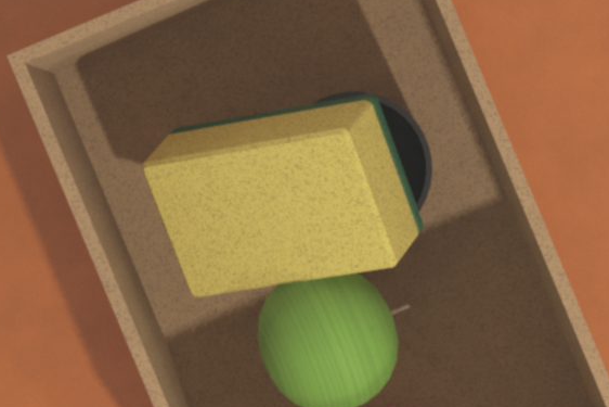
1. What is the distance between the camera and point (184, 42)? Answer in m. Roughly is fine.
2
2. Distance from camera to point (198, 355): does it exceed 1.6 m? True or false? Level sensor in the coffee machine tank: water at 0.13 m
true
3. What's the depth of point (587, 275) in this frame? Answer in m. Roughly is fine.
2
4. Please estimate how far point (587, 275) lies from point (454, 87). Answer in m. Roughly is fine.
0.1
